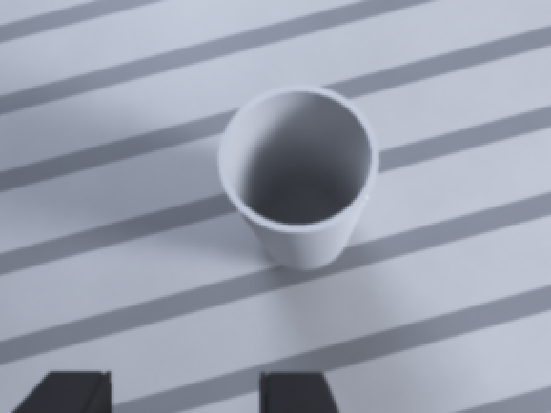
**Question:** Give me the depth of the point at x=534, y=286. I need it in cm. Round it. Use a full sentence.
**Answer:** Along the camera's viewing axis, the point at x=534, y=286 is 42 cm out.

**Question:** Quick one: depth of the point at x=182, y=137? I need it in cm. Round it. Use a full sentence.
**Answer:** In camera coordinates, the point at x=182, y=137 has a depth of 46 cm.

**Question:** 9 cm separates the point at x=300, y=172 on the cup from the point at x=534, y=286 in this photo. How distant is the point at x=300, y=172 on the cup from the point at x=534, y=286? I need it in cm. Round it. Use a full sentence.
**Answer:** The 3D distance between the point at x=300, y=172 on the cup and the point at x=534, y=286 comes to 9 cm.

